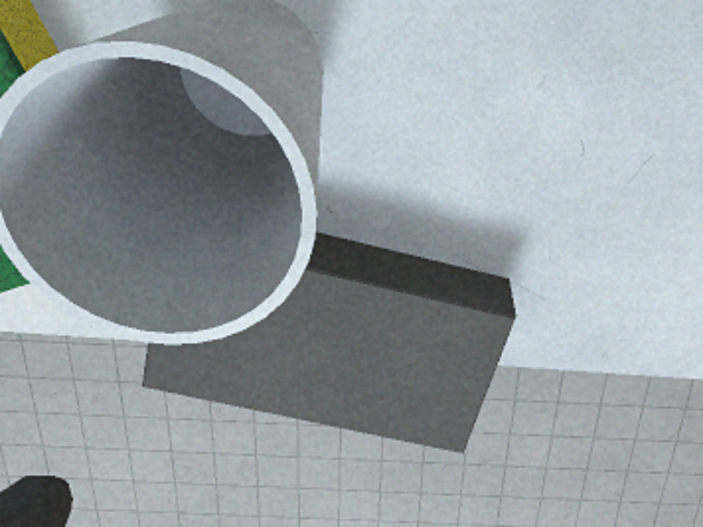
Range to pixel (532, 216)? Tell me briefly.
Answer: Its depth is about 281 mm.
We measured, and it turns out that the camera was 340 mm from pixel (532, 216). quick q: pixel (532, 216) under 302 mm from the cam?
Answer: Nope
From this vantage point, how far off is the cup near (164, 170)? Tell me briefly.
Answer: 287 mm.
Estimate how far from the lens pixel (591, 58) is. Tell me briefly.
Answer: 306 mm.
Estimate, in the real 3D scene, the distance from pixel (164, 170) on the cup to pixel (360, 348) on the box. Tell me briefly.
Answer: 109 mm
